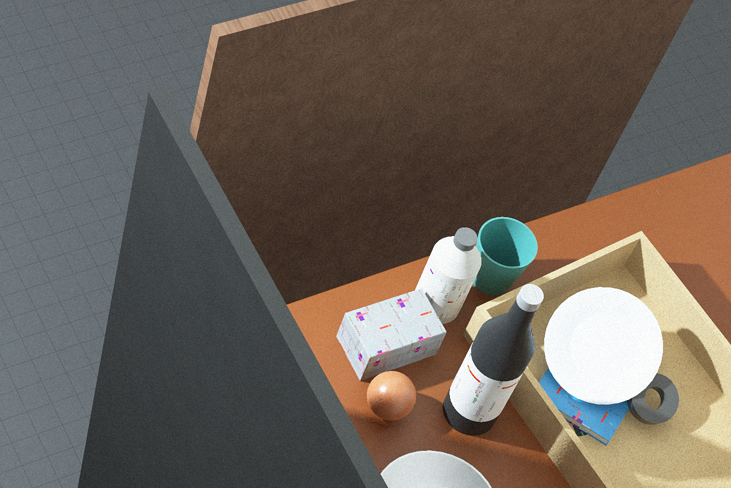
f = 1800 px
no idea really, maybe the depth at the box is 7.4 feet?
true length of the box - 0.4 feet
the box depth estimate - 8 feet
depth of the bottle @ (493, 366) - 7.5 feet
